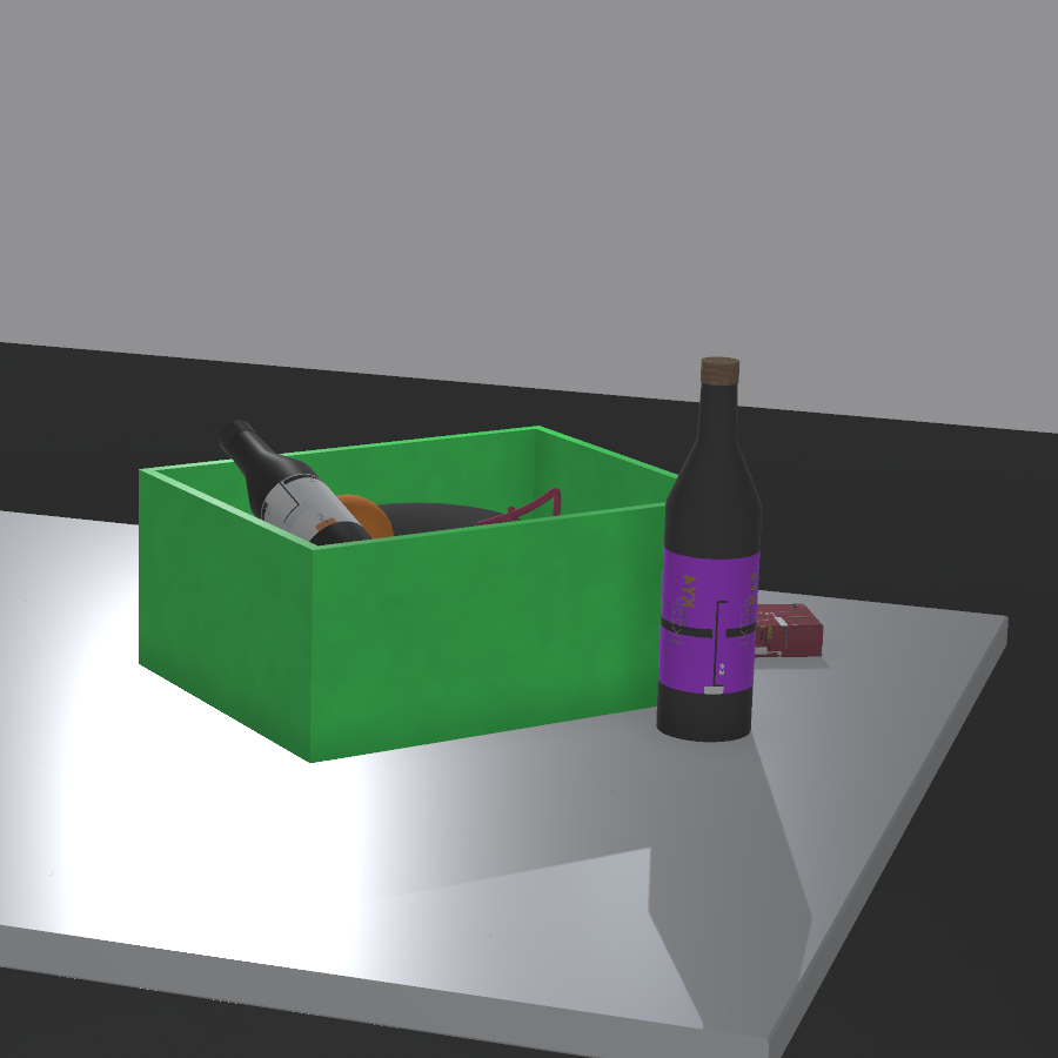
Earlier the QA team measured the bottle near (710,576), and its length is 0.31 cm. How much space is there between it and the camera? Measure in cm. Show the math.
0.31 cm can't be right, so I'll go by the picture.
Real size ≈ 30.6 cm
Opposite edges: (702, 741), (720, 357)
Apparent size = √((720 - 702)² + (741 - 357)²) = 384 px
Focal length ≈ 3170 px
Depth = focal length · real size / apparent size = 3170 · 30.6 / 384 = 252.6 cm
